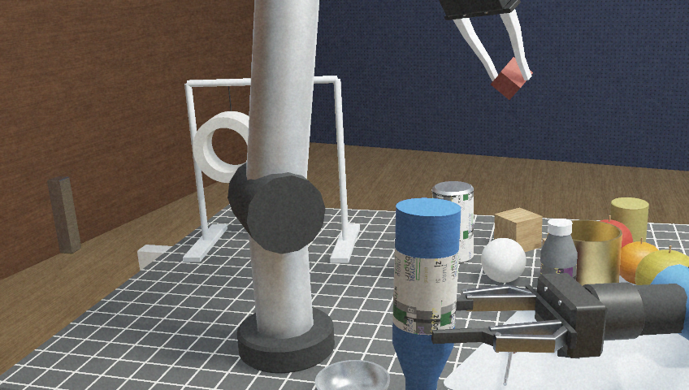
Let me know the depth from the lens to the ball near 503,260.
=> approximately 1.071 m
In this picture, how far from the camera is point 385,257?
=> approximately 1.225 m
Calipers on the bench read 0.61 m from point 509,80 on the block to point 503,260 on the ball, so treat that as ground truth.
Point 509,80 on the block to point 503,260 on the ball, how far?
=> 0.61 m
